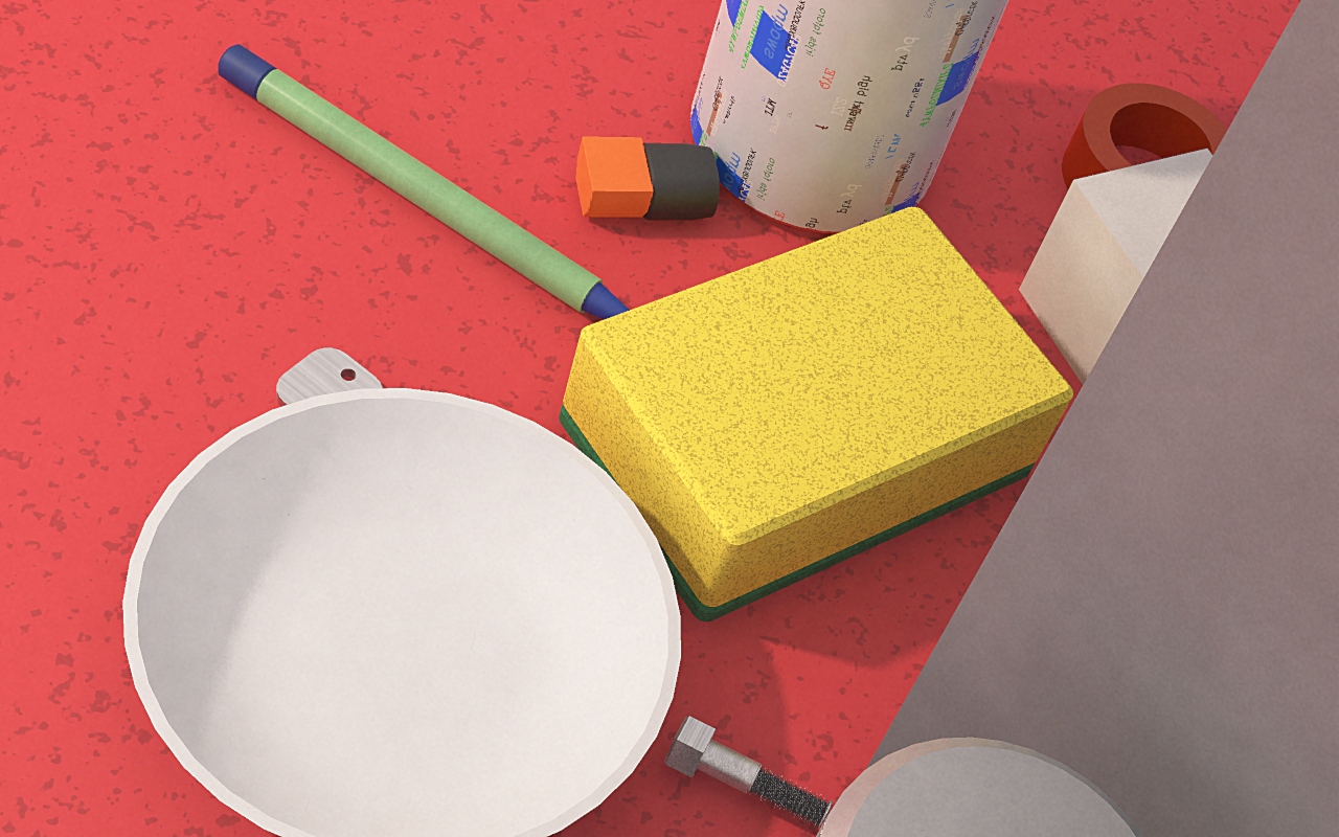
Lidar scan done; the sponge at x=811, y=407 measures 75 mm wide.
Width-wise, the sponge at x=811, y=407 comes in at 75 mm.
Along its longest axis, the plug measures 38 mm.
